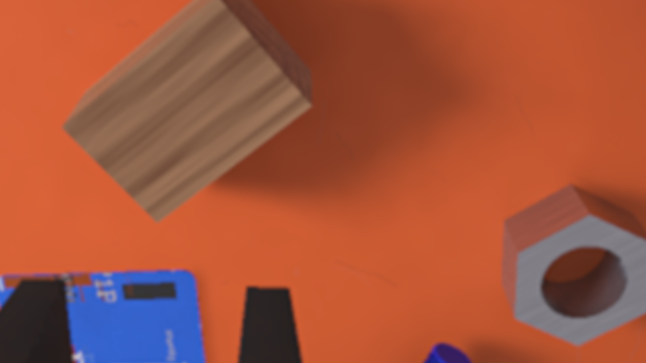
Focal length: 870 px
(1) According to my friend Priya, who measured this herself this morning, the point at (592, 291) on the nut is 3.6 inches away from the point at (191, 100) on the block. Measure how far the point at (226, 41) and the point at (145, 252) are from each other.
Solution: 2.3 inches
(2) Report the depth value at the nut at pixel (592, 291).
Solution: 7.1 inches
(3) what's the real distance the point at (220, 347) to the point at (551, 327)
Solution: 2.8 inches
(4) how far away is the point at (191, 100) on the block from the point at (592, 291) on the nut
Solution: 3.6 inches
